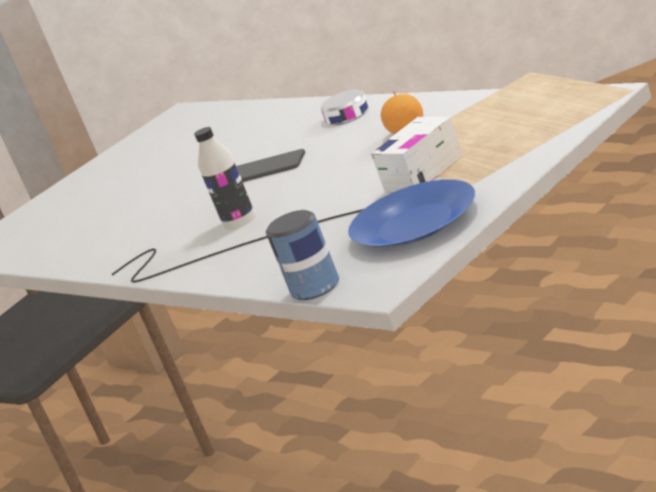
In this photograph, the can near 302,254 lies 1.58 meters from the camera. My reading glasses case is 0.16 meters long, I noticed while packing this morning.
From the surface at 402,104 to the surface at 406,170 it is 0.19 meters.
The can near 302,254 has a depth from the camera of 1.58 meters.
